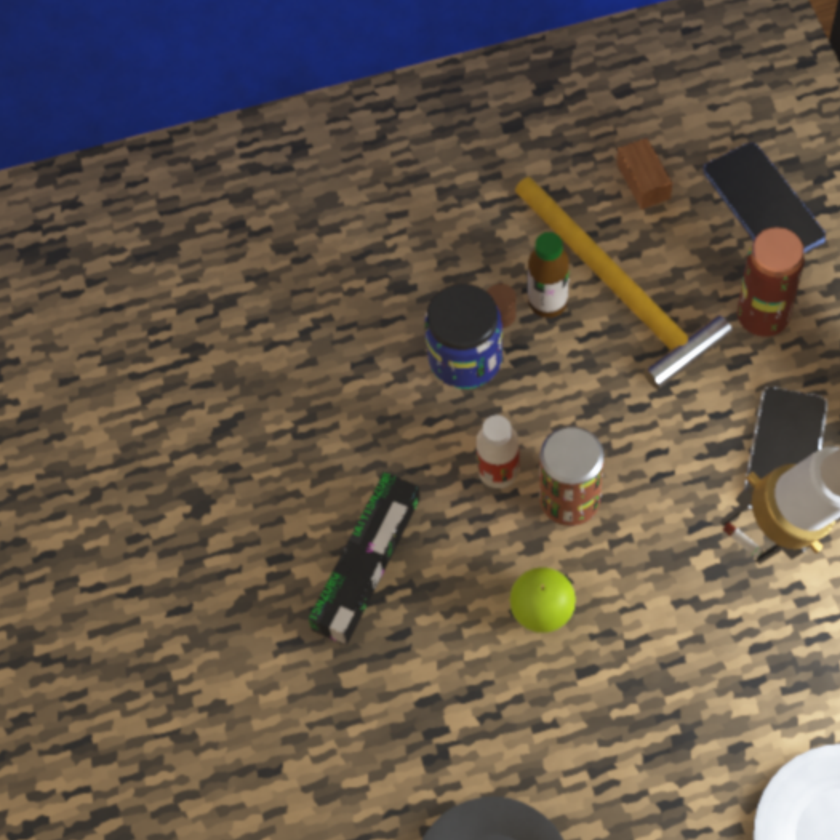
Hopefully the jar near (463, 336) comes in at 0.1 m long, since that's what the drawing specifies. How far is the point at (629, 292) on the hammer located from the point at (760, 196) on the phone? 0.21 m
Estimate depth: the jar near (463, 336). 2.01 m
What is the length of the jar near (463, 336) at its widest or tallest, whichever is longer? 0.12 m
